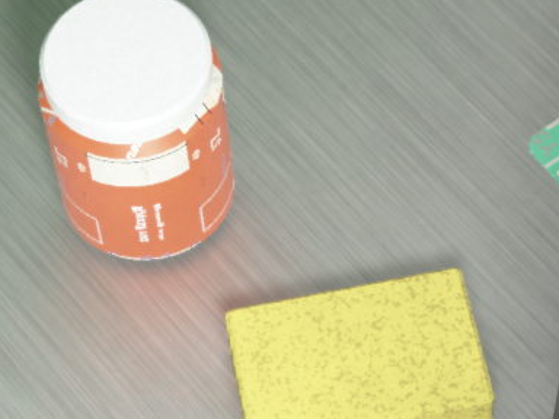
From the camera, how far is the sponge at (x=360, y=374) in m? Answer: 1.032 m.
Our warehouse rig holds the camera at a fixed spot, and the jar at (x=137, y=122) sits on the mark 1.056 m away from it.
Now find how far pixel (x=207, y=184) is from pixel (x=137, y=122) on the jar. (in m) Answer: 0.07 m.
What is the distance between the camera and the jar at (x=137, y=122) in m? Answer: 1.056 m.
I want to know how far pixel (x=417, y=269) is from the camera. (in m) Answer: 1.141 m.
